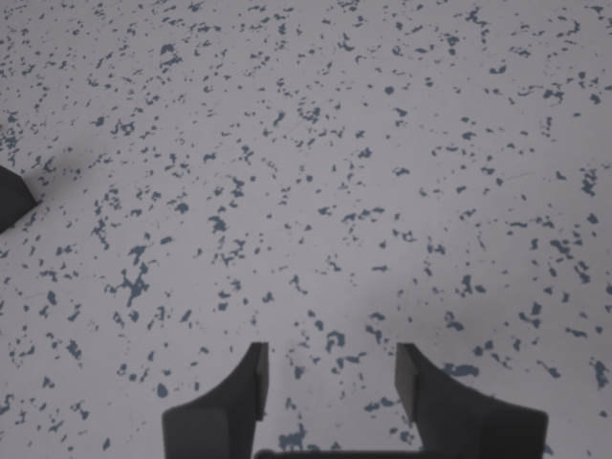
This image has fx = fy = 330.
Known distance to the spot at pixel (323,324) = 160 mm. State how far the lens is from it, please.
160 mm
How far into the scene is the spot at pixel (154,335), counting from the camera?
approximately 172 mm
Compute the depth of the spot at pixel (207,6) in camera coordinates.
approximately 268 mm
